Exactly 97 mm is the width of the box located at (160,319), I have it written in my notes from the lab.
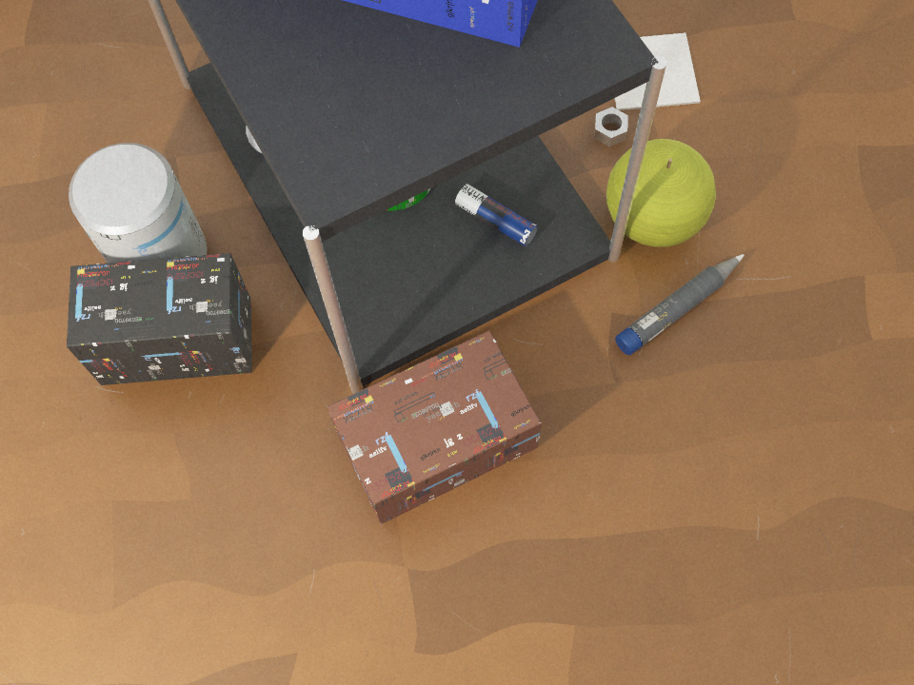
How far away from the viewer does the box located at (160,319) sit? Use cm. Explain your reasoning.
Real size = 9.7 cm, as given
Edge pixels: (68, 327), (250, 312)
Apparent size = sqrt((250 - 68)**2 + (327 - 312)**2) = 183 px
Focal length ~ 1140 px
Depth = focal length * real size / apparent size = 1140 * 9.7 / 183 = 60.4 cm
